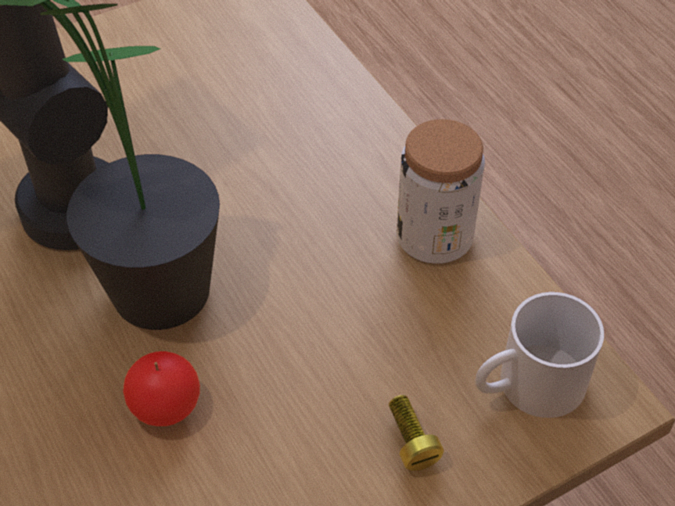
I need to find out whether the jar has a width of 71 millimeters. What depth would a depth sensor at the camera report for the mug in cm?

about 105.4 cm

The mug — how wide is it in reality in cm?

about 8.1 cm

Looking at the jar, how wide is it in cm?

about 7.9 cm

